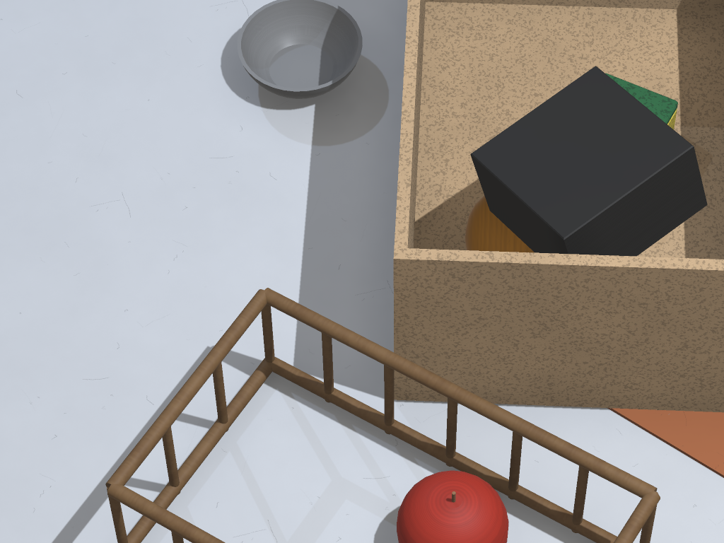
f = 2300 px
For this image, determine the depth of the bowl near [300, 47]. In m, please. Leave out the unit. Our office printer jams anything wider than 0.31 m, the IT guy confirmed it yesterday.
1.8
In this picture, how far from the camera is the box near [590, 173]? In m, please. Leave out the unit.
1.53
